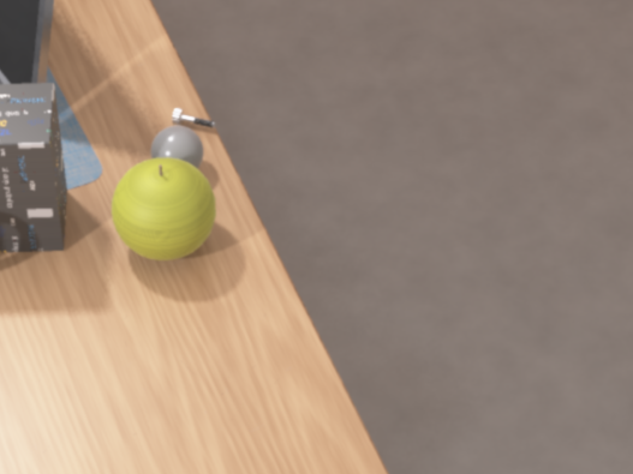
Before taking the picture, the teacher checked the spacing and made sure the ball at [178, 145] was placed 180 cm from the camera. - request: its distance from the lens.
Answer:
180 cm
